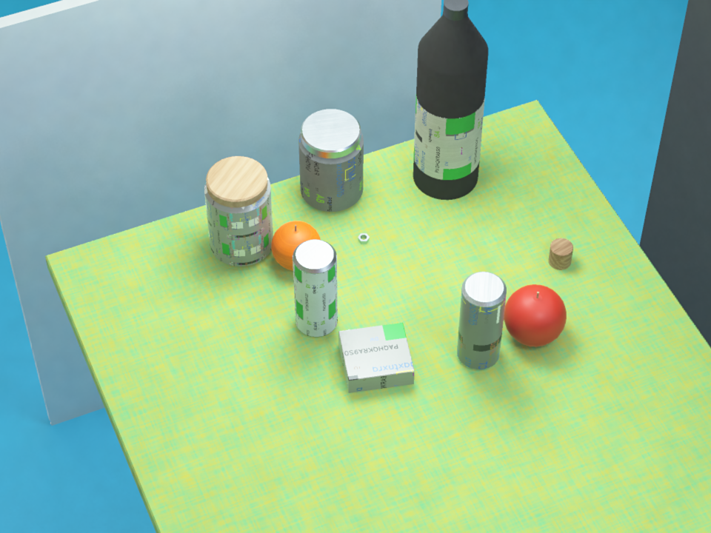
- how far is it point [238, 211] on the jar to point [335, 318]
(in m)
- About 0.18 m.
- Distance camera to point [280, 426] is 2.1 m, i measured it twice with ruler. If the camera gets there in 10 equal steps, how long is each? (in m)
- 0.21 m.
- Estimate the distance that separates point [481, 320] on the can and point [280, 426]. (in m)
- About 0.28 m.
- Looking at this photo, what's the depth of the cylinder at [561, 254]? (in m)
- About 2.23 m.
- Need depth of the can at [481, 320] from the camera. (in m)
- About 2.07 m.
